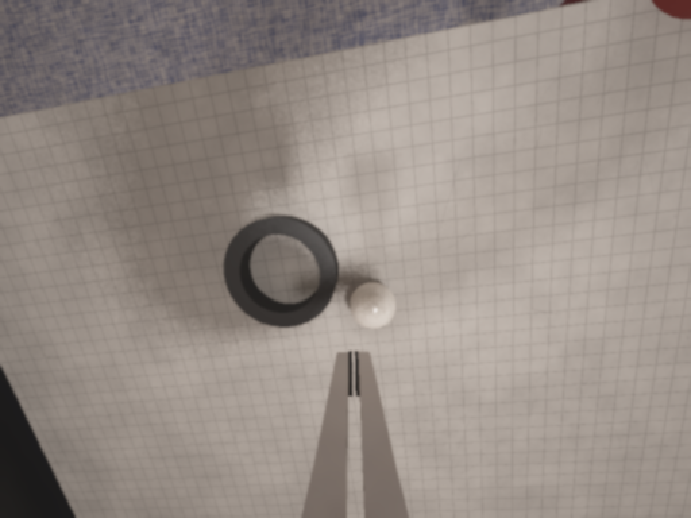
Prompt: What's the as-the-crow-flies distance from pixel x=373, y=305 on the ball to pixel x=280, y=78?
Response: 213 mm

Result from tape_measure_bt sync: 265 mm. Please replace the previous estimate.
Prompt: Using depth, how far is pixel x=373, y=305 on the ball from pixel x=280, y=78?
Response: 265 mm

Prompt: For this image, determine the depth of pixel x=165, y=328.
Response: 359 mm

